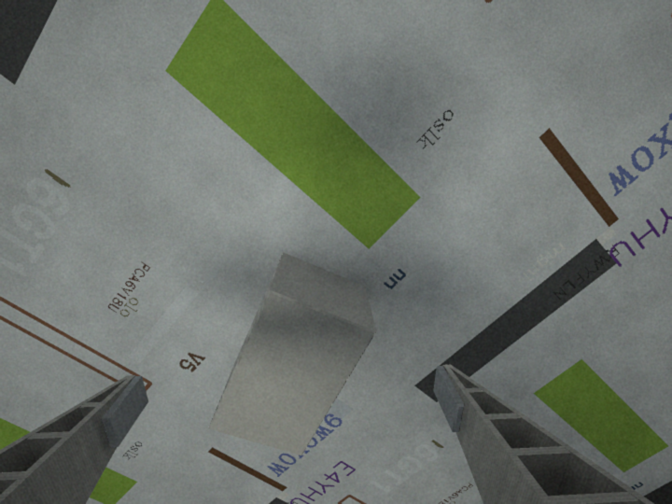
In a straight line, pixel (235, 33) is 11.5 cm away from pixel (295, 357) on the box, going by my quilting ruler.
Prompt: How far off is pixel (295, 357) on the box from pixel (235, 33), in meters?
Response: 0.115 metres

